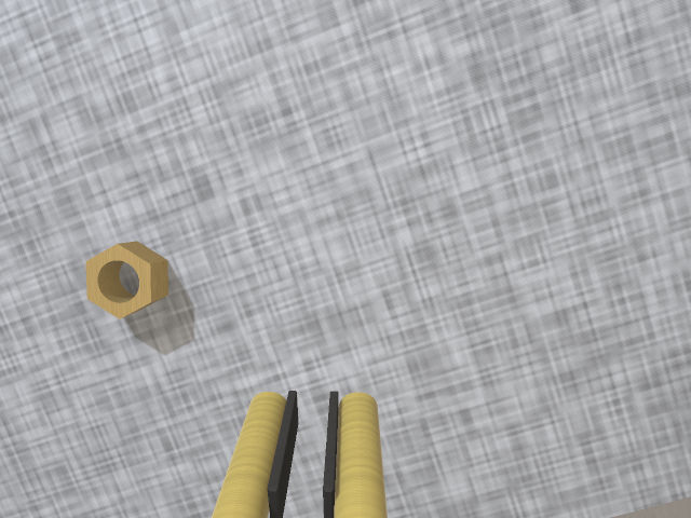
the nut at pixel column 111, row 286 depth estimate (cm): 24.4
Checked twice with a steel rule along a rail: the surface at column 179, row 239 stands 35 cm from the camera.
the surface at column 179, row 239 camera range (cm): 35
